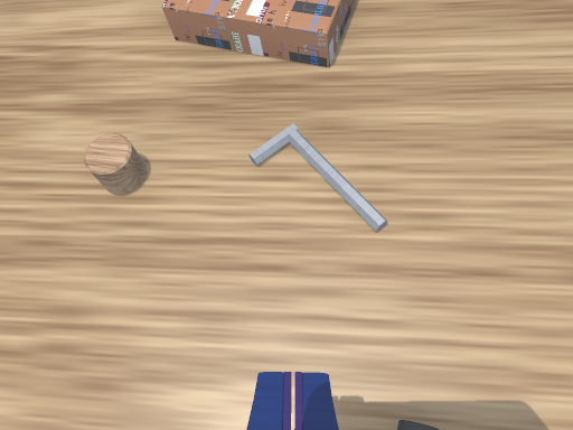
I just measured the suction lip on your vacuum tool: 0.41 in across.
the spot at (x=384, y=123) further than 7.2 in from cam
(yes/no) yes
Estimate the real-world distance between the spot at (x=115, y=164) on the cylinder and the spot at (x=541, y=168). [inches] roughly 7.2 in
